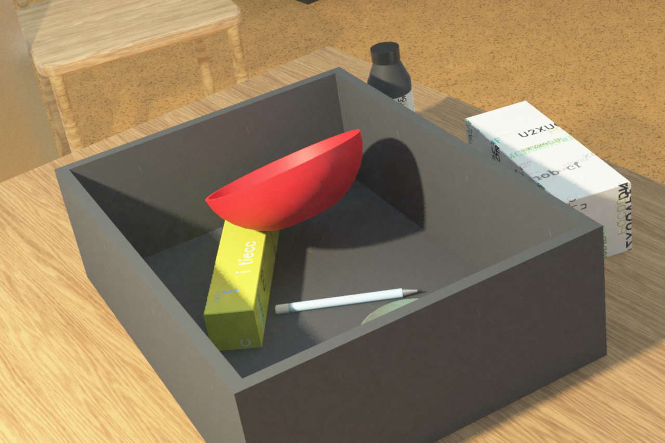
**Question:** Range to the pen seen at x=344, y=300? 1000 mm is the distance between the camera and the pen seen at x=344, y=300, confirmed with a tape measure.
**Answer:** 1000 mm

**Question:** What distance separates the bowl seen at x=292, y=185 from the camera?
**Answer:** approx. 965 mm

